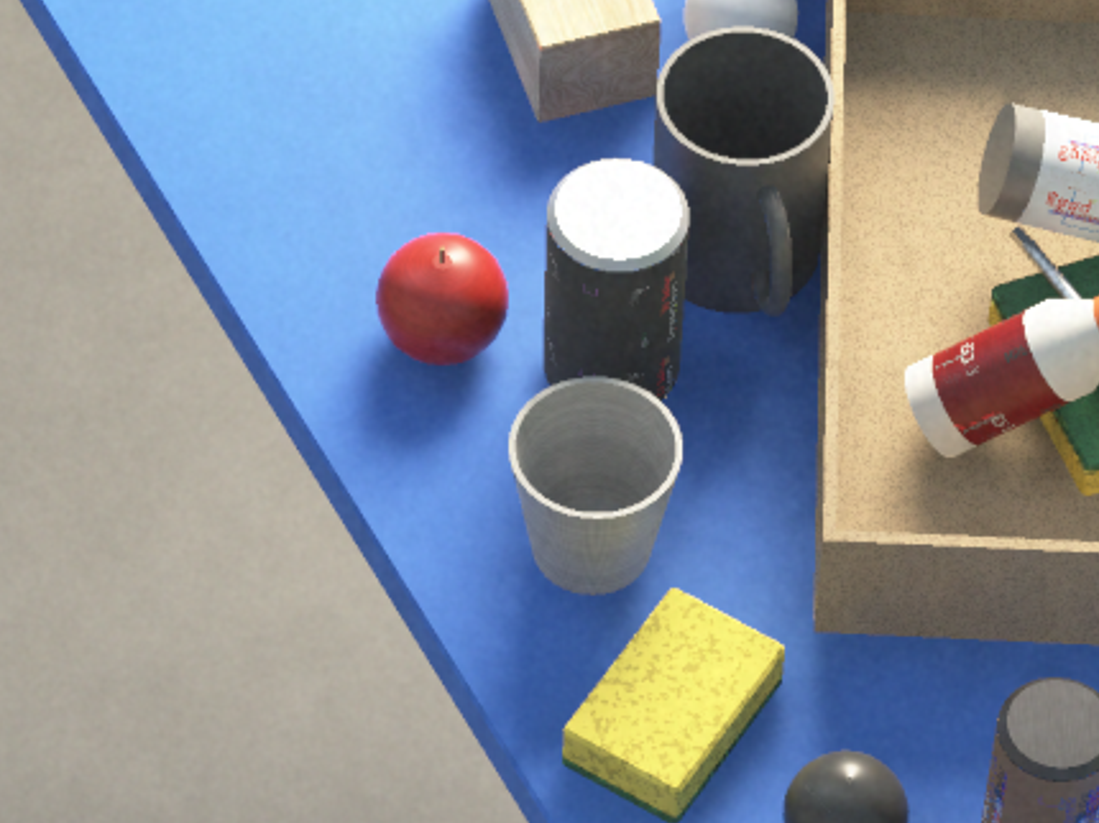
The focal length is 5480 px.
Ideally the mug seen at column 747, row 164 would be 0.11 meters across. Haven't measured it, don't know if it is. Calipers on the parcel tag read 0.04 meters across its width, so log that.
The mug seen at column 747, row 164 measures 0.08 meters across.
